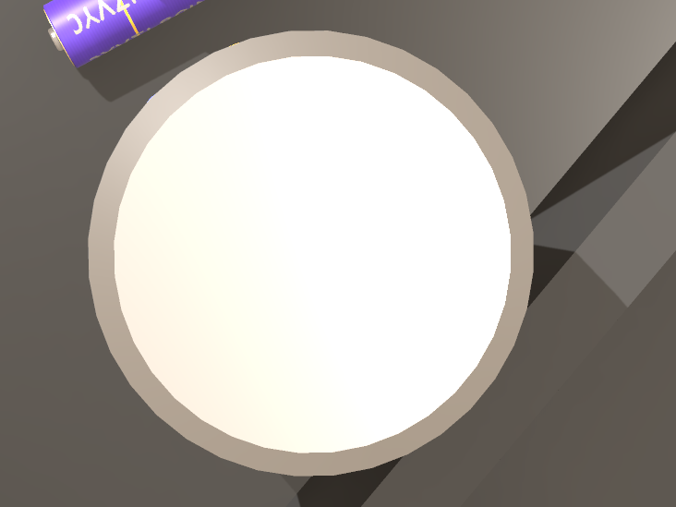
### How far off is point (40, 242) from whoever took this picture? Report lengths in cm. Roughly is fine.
Point (40, 242) is at a depth of 41 centimeters.

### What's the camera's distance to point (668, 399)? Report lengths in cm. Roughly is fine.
Point (668, 399) has a depth from the camera of 41 centimeters.

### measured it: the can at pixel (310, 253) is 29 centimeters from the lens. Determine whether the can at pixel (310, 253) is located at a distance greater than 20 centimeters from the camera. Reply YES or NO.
YES.

